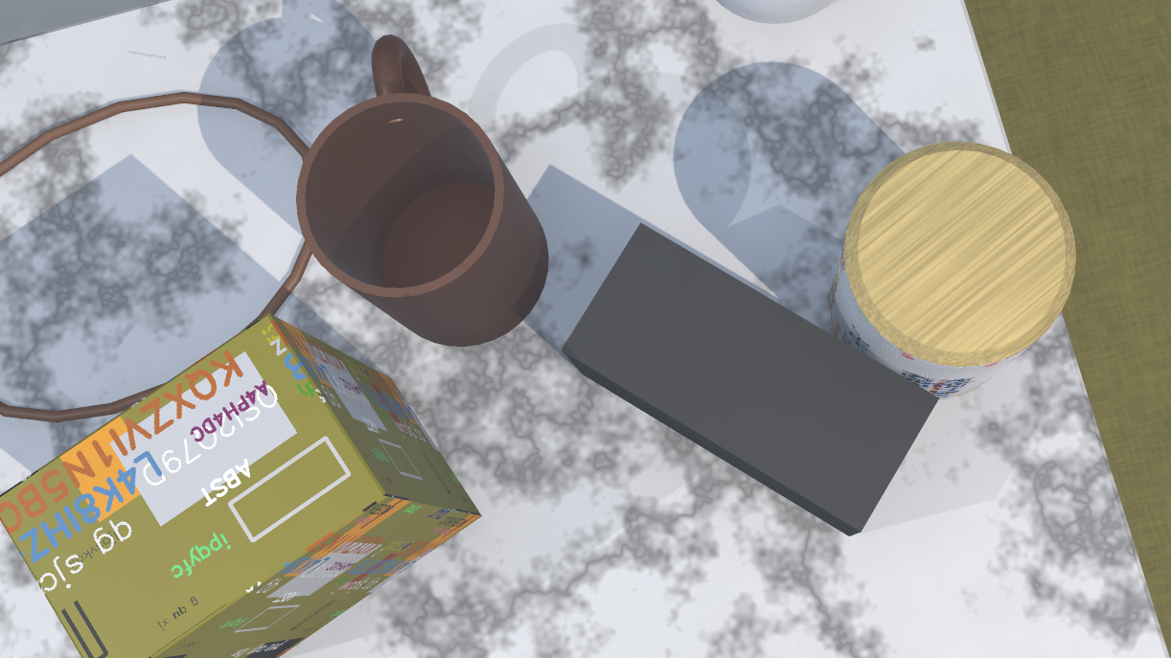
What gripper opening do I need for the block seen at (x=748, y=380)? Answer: roughly 5.6 cm
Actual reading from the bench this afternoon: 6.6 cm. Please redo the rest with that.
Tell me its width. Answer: 6.6 cm
